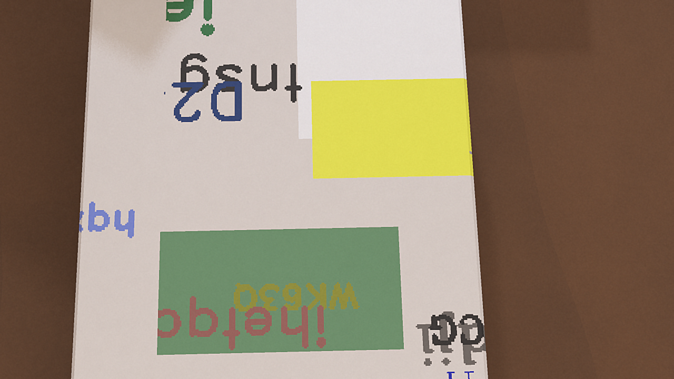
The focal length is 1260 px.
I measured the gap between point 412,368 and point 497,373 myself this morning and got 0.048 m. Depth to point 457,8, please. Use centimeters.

About 32.7 centimetres

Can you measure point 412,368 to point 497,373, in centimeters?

4.8 centimetres

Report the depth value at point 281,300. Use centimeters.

About 29.7 centimetres

